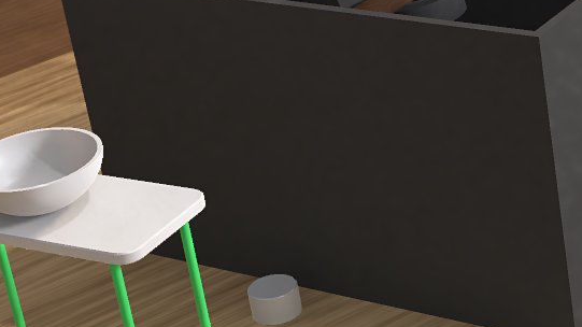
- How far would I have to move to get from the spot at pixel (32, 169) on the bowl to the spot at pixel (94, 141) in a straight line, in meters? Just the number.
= 0.05
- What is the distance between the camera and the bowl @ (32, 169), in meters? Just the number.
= 1.35
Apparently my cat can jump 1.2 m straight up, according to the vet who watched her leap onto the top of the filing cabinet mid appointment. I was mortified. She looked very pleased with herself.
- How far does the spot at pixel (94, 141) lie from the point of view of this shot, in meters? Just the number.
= 1.33
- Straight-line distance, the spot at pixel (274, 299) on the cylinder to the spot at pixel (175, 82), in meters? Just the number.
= 0.17
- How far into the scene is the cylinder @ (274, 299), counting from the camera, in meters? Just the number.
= 1.46
